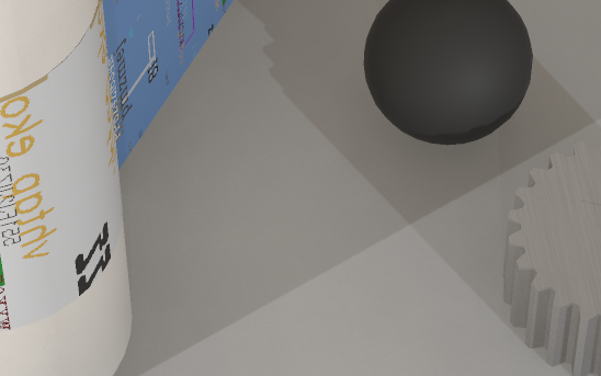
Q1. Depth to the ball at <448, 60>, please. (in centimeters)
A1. I'd say 61.4 cm.

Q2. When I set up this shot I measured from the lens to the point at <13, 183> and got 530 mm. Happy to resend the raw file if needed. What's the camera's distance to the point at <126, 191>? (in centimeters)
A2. That's 64 cm.

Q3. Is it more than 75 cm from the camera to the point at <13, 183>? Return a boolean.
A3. false

